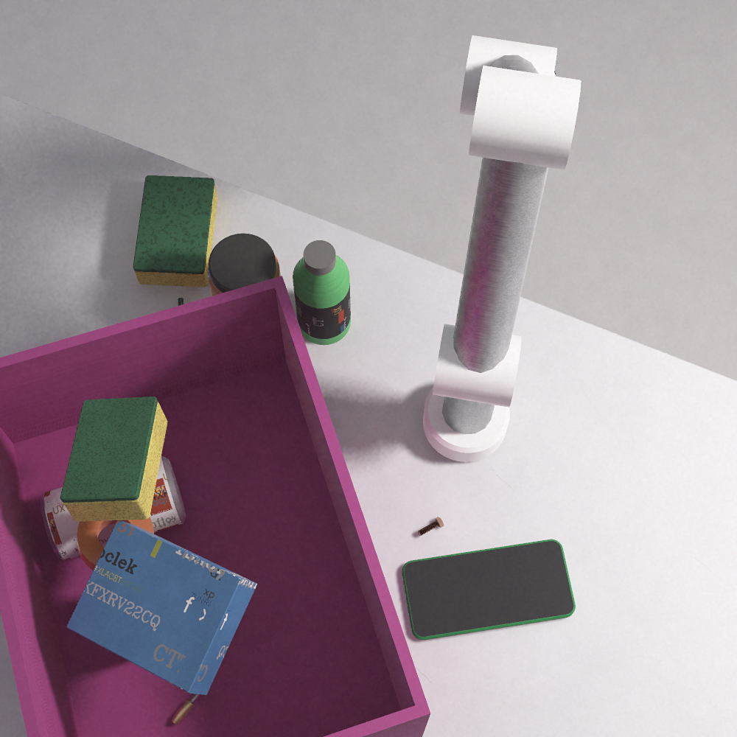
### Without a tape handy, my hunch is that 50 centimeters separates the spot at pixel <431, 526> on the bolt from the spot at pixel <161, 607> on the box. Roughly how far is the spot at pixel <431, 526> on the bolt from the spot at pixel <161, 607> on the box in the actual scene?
Roughly 29.1 centimeters.

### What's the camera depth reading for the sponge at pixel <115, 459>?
Roughly 103.5 centimeters.

